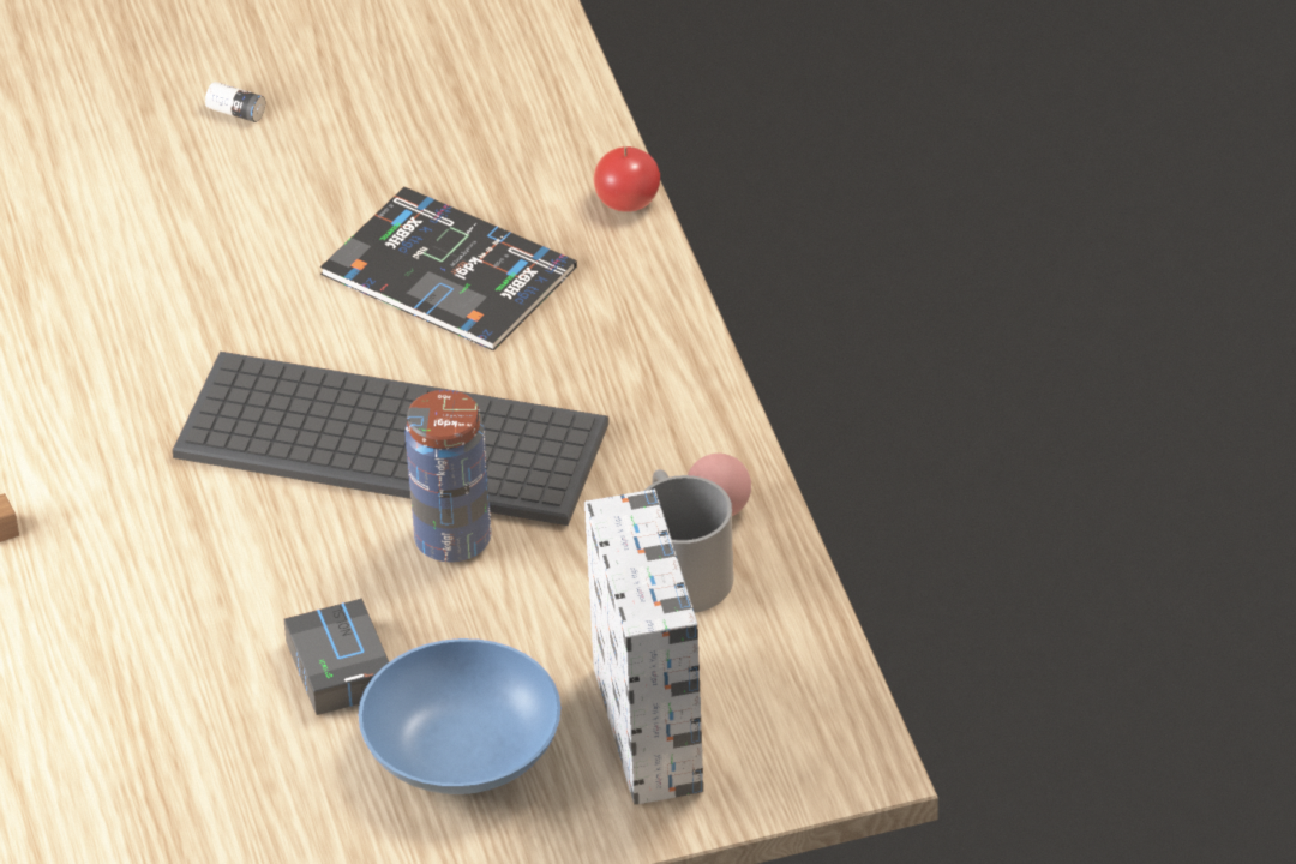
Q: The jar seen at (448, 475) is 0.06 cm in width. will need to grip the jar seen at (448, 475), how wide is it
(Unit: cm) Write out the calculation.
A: 0.06 cm can't be right, so I'll go by the picture.
Depth ≈ 451.9 cm
Opposite edges: (409, 478), (486, 473)
Size in pixels = sqrt((486 - 409)^2 + (478 - 473)^2) = 77 px
Focal length ≈ 5370 px
Real size = depth * size in pixels / focal length = 451.9 * 77 / 5370 = 6.5 cm
